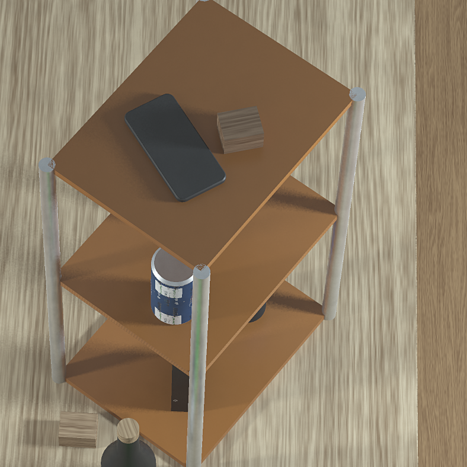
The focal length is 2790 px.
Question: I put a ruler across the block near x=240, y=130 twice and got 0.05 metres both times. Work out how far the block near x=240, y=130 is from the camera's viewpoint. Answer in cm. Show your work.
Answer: True span ≈ 5.0 cm, as given
Endpoints: (218, 133), (261, 126)
Span in the image = √((261 - 218)² + (133 - 126)²) = 44 px
Depth = focal length · true span / span in the image = 2790 · 5.0 / 44 = 317.0 cm
